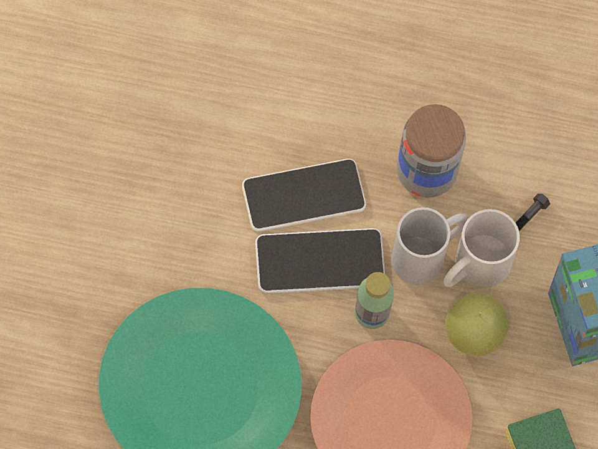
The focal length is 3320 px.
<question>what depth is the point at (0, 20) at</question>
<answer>4.3 meters</answer>
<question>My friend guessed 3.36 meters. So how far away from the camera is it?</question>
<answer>4.3 meters</answer>
